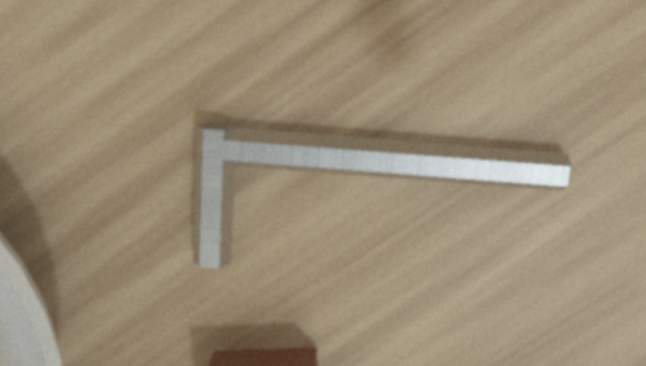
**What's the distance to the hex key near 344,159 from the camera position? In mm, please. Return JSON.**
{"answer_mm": 181}

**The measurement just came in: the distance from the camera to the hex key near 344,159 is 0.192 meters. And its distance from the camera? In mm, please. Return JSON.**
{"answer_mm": 192}

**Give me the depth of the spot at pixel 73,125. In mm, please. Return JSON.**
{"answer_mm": 201}

